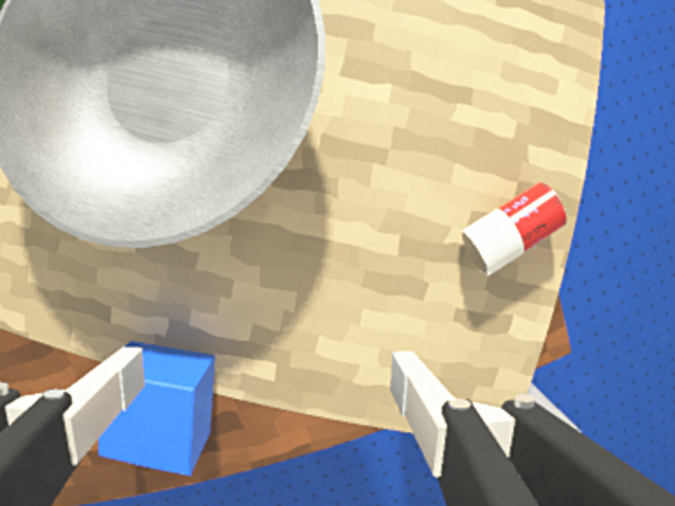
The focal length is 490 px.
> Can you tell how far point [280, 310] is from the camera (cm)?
25.3
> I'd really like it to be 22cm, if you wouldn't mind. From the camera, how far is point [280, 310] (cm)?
25.3
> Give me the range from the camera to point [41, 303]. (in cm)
24.7
